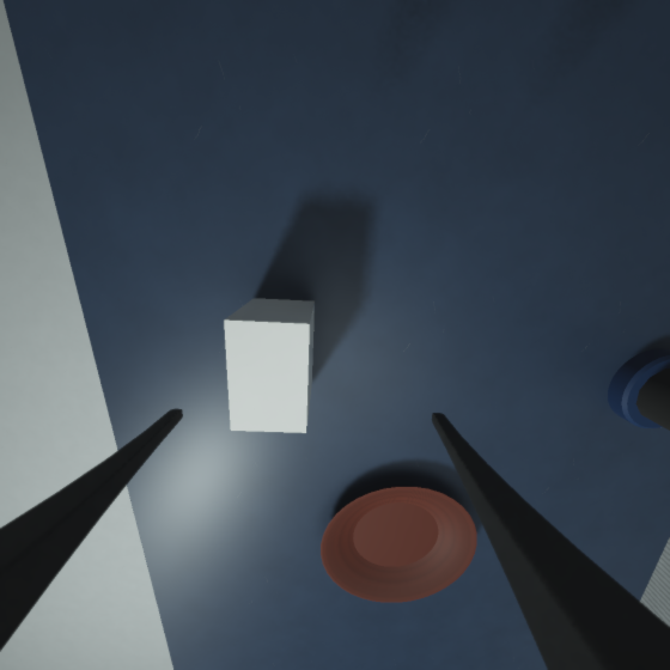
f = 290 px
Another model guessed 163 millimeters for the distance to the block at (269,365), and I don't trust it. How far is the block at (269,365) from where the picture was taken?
About 221 millimeters.
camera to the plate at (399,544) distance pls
About 393 millimeters.
